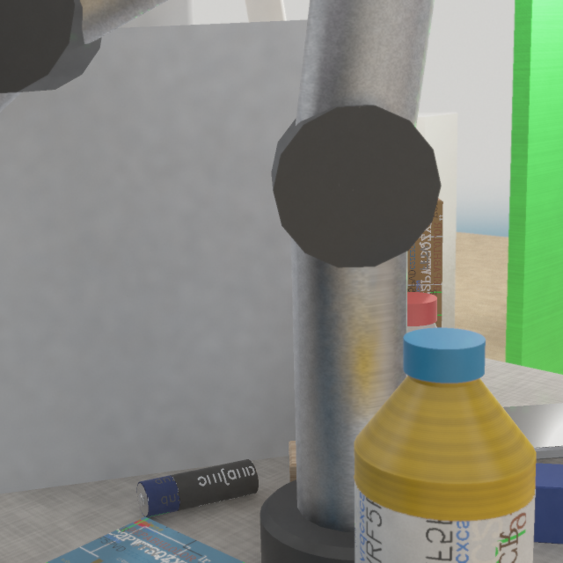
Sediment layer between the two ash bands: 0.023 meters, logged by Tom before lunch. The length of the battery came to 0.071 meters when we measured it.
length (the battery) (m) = 0.071
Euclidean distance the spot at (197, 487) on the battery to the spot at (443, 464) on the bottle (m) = 0.22
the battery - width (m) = 0.02
